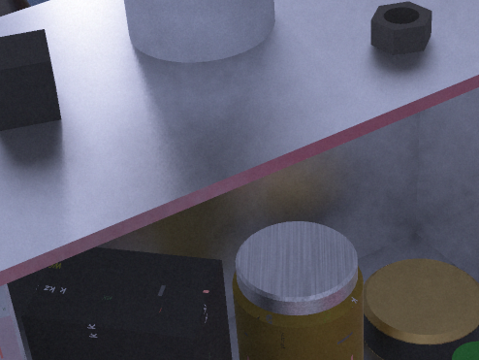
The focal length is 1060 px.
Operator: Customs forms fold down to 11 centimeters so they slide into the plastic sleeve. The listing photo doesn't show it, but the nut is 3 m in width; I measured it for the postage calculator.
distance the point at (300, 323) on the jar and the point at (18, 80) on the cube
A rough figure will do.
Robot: 26 centimeters
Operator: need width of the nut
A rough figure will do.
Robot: I think there's been a mix-up: it looks like 3 centimeters, not 3 m.
